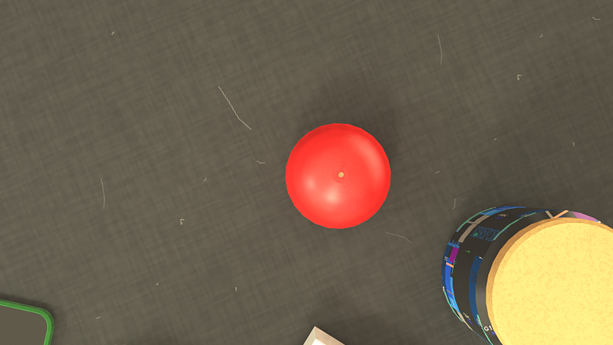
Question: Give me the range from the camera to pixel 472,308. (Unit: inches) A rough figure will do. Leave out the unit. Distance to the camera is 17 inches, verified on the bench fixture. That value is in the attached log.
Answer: 17

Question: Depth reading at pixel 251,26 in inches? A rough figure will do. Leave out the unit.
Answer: 21

